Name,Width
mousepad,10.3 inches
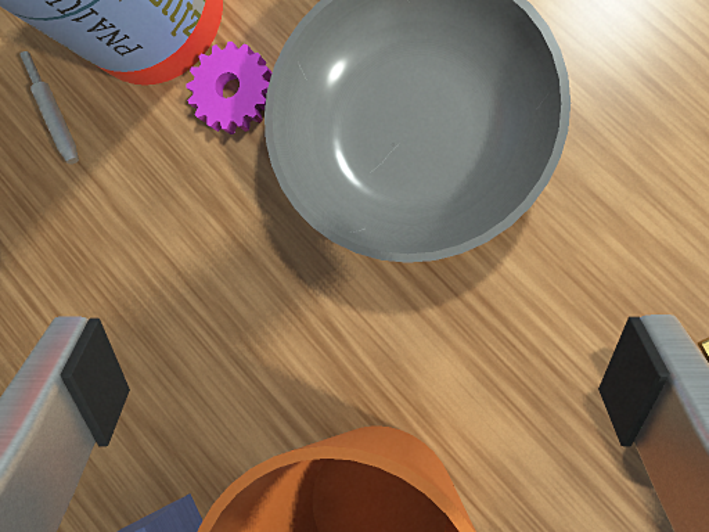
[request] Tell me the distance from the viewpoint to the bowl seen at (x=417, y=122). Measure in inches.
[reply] 8.5 inches
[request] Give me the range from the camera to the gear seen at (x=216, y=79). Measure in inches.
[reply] 9 inches
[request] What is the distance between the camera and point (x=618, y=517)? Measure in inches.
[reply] 7.8 inches
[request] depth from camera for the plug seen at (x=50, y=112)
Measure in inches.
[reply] 9.6 inches
